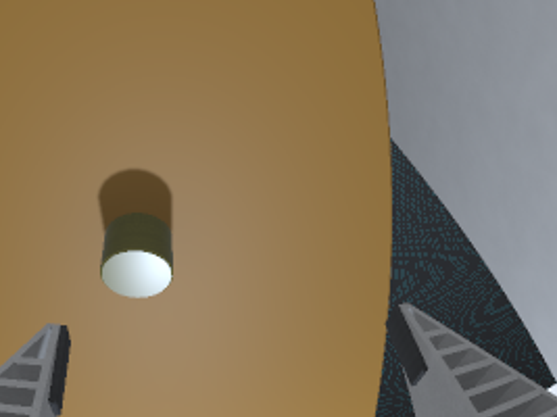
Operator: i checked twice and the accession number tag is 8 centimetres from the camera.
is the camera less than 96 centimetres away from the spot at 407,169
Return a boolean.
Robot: False
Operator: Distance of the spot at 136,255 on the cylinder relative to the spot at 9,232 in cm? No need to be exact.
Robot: 9 centimetres
